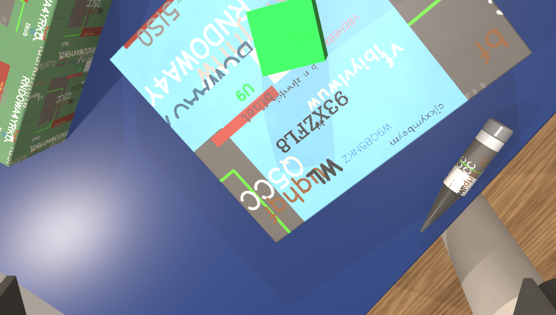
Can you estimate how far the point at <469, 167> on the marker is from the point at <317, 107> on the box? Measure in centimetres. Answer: Going straight from the point at <317, 107> on the box to the point at <469, 167> on the marker covers 11.5 cm.
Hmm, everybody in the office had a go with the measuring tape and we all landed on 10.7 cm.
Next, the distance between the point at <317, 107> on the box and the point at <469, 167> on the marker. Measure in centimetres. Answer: Measured point to point, the point at <317, 107> on the box and the point at <469, 167> on the marker are 10.7 cm apart.
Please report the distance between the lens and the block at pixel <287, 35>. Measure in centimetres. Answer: Relative to the camera, the block at pixel <287, 35> sits at a depth of 24.7 cm.
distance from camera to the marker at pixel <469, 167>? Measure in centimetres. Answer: Relative to the camera, the marker at pixel <469, 167> sits at a depth of 30.9 cm.
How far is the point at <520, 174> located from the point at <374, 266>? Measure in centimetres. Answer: Measured in 3D, the distance from the point at <520, 174> to the point at <374, 266> is 79.3 cm.
